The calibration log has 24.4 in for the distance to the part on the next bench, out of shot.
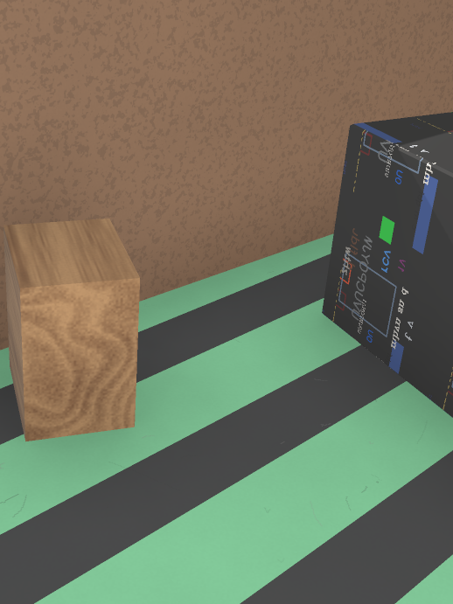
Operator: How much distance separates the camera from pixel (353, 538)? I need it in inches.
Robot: 9.1 in
